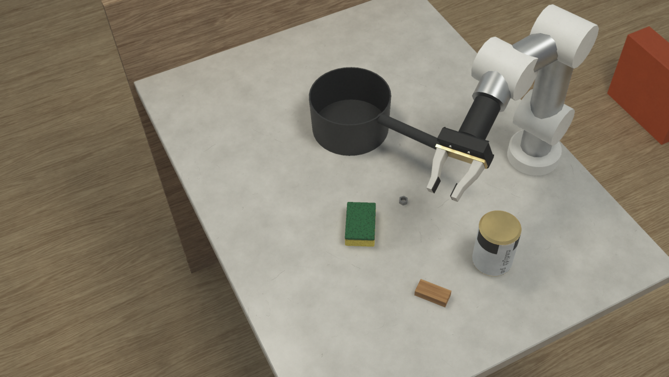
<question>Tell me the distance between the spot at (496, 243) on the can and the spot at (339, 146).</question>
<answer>Roughly 1.4 feet.</answer>
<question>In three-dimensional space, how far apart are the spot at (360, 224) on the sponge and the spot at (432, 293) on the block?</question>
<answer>Roughly 0.6 feet.</answer>
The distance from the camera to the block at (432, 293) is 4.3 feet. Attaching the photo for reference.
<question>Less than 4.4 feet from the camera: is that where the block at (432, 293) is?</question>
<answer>Yes.</answer>
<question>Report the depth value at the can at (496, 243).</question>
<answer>Roughly 4.2 feet.</answer>
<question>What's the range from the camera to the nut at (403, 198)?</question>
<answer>Roughly 4.8 feet.</answer>
